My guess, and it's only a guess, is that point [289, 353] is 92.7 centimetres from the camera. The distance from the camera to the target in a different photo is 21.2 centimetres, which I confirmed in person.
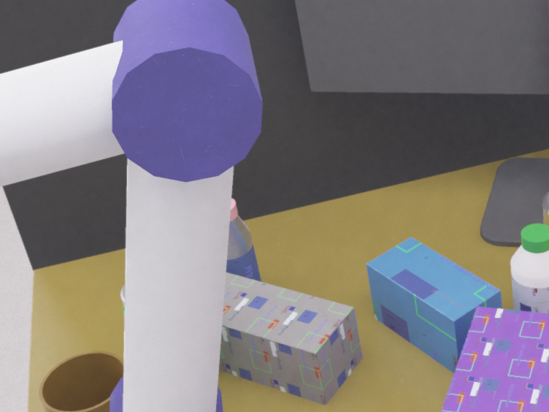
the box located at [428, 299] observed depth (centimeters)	107
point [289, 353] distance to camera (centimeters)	106.6
